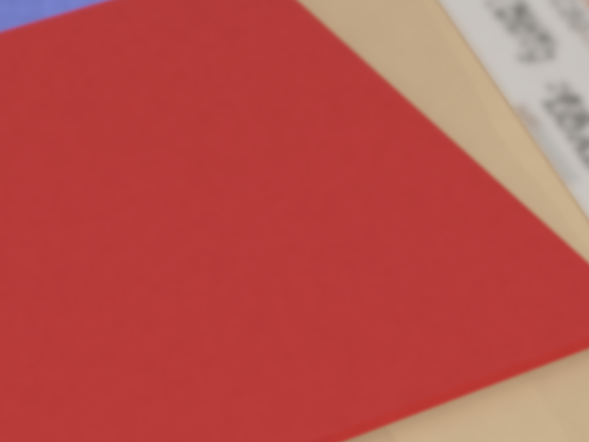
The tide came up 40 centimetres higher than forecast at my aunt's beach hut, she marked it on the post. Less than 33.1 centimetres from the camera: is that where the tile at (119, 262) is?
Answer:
no
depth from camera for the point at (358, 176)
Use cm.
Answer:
roughly 41.9 centimetres
